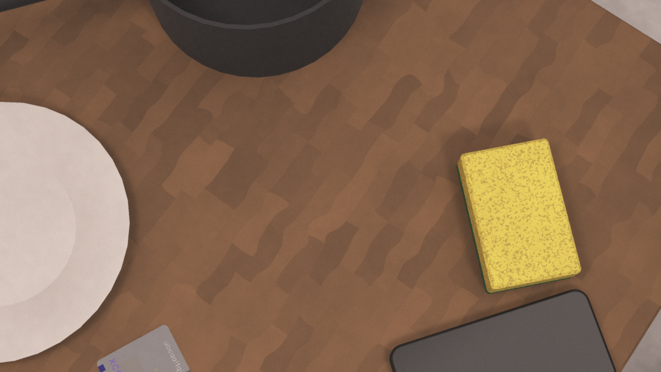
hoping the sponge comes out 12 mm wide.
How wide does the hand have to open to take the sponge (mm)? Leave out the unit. 65
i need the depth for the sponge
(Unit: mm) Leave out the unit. 658
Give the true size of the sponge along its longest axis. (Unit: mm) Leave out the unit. 97
